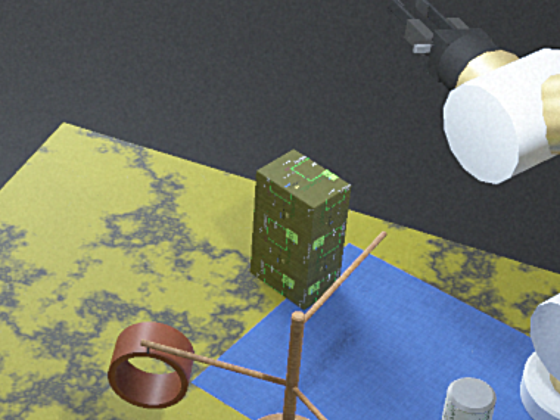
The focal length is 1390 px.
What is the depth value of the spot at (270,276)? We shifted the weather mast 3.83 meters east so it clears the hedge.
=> 1.81 meters.
